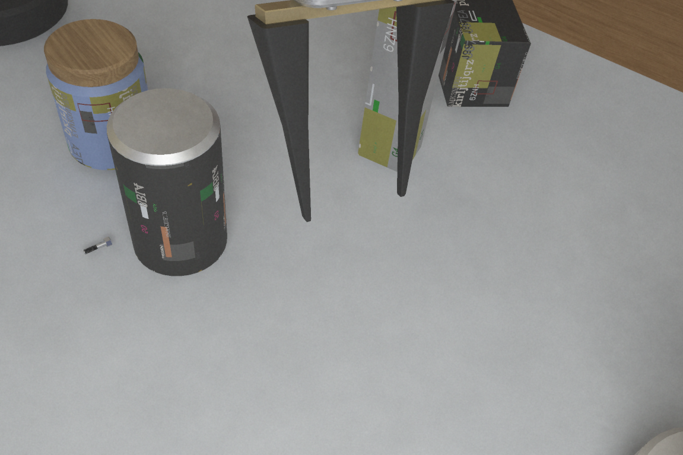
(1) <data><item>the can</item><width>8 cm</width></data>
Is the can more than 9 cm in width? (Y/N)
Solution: N
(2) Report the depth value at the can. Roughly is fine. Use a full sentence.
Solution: Relative to the camera, the can sits at a depth of 53 cm.
